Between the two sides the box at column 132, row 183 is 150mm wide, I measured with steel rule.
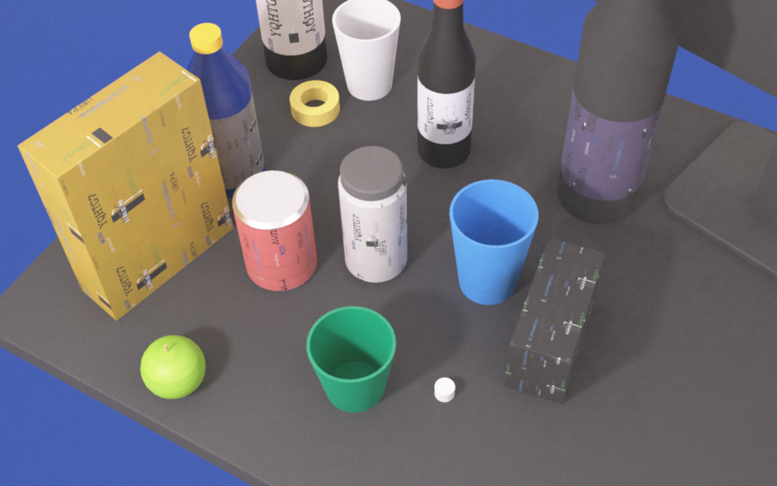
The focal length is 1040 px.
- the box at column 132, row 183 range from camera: 818mm
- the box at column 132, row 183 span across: 150mm
